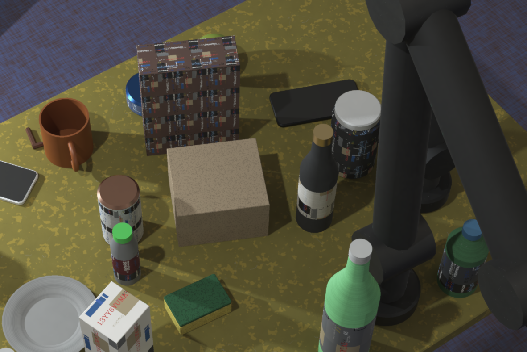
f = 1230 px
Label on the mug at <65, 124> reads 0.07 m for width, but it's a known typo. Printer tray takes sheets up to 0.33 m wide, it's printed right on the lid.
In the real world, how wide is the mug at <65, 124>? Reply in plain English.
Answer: About 0.08 m across.
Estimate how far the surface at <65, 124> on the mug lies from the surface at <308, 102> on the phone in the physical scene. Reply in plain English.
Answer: I'd say 0.42 m.
